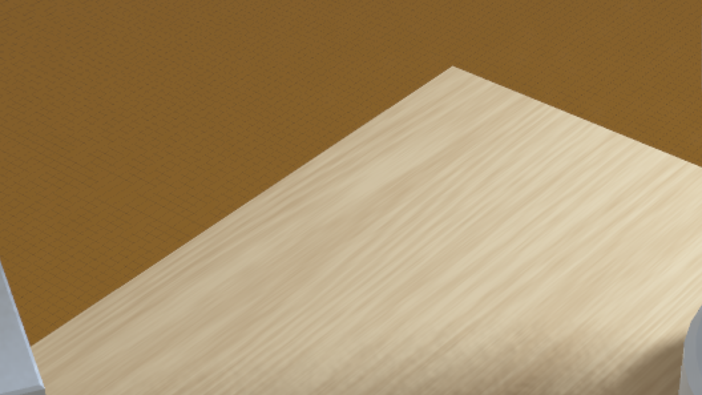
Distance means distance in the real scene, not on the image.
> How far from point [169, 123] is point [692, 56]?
about 64.3 cm
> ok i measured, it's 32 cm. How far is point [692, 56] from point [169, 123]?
32 cm
